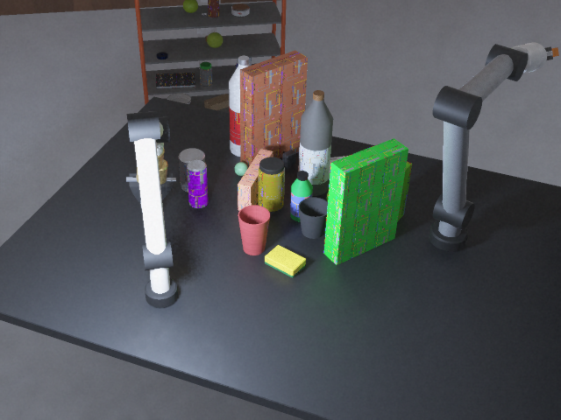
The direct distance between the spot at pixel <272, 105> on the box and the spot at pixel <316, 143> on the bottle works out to 0.2 m.
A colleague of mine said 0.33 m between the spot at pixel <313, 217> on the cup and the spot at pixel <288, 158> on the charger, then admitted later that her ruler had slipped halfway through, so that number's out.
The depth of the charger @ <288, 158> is 2.26 m.
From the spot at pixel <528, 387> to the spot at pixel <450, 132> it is 0.58 m.
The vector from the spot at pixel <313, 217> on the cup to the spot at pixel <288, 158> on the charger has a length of 0.35 m.
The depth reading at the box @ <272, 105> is 2.16 m.
